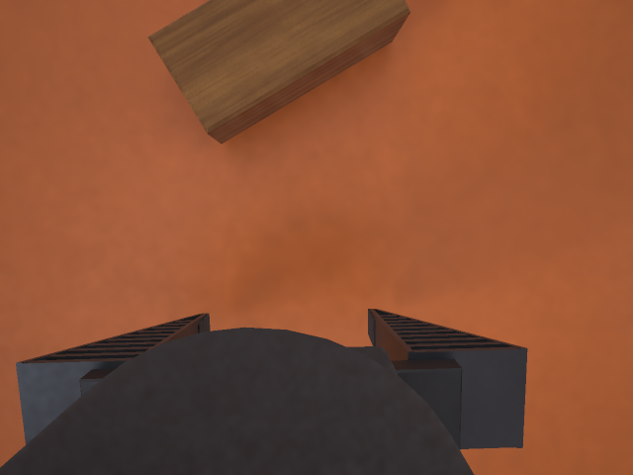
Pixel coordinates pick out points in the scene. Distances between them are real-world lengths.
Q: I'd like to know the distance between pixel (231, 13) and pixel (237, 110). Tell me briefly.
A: About 33 mm, straight-line.
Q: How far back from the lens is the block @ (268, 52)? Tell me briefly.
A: Approximately 131 mm.
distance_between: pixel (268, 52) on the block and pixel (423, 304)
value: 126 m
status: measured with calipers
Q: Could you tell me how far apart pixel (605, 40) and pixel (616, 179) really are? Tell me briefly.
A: Roughly 63 mm.
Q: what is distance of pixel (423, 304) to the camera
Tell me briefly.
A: Roughly 175 mm.
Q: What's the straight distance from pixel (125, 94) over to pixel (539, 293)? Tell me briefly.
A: About 208 mm.
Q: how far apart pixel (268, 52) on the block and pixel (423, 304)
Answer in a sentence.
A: That 126 m doesn't fit this picture. I'd estimate 126 mm.
